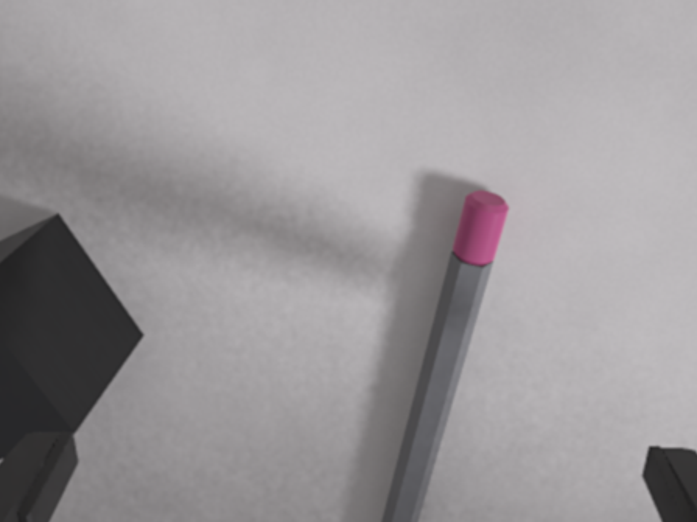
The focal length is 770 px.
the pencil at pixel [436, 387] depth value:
0.157 m
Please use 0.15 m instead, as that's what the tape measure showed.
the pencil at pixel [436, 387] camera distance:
0.15 m
